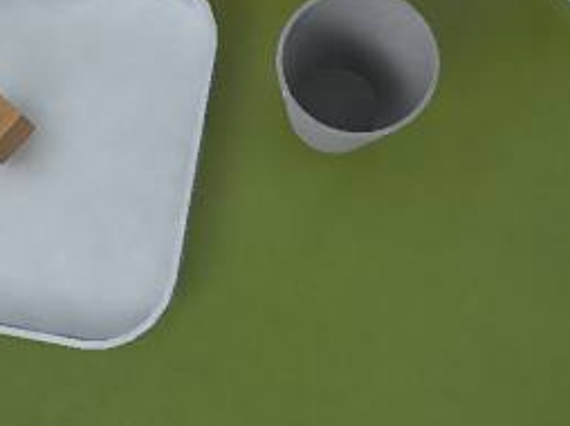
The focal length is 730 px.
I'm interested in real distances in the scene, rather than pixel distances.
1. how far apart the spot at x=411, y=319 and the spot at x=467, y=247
approx 5.8 centimetres
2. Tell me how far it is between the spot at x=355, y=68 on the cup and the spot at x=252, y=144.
About 8.4 centimetres, straight-line.
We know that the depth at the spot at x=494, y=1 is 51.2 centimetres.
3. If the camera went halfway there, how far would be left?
That comes to 25.6 centimetres.
